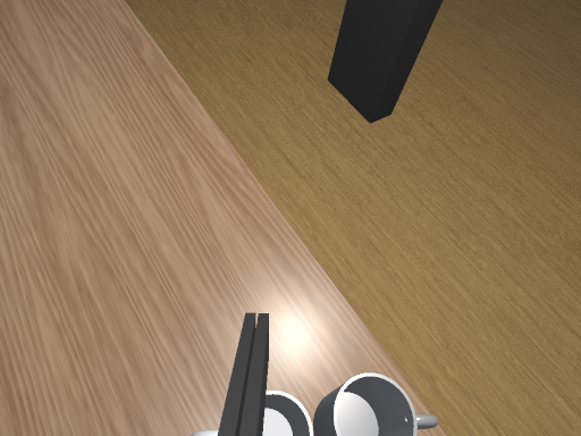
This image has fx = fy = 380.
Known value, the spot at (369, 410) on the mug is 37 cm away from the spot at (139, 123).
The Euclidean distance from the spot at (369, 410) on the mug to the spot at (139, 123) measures 37 cm.
